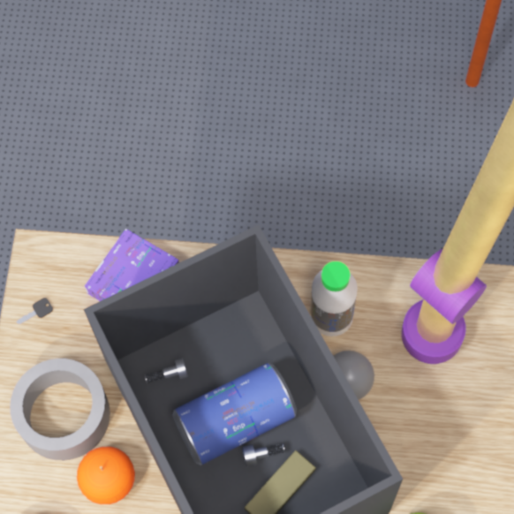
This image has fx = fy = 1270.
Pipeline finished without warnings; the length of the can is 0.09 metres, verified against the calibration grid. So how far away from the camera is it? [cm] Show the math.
Real size = 9.0 cm (your figure)
Endpoints: (183, 439), (287, 387)
Size in pixels = √((287 - 183)² + (439 - 387)²) = 116 px
Depth = focal length · real size / size in pixels = 1270 · 9.0 / 116 = 98.5 cm
